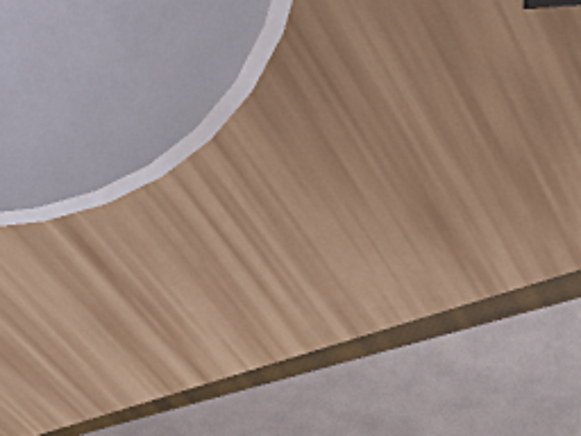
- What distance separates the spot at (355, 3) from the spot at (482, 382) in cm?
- approx. 138.7 centimetres
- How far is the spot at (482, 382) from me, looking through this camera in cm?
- approx. 156.3 centimetres
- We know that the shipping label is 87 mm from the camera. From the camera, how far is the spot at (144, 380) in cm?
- approx. 31.7 centimetres
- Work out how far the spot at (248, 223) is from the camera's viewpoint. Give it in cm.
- approx. 27.5 centimetres
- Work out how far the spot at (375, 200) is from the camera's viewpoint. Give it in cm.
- approx. 26.3 centimetres
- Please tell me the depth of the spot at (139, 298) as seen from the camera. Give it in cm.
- approx. 29.7 centimetres
